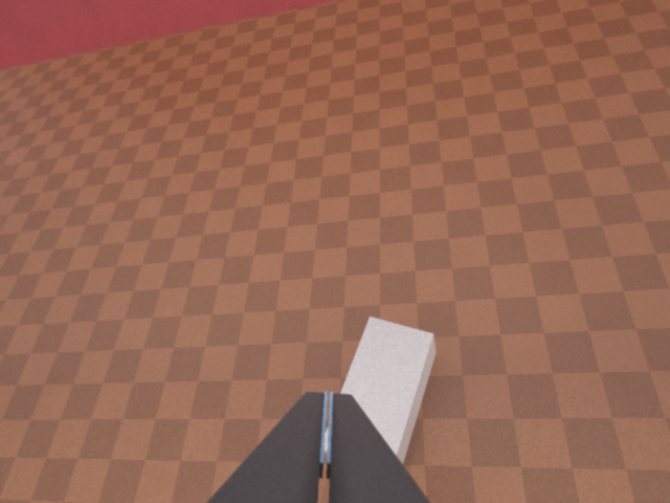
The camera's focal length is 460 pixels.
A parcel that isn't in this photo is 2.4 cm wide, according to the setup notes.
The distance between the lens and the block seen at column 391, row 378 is 19 cm.
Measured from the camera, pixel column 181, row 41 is 42.9 cm away.
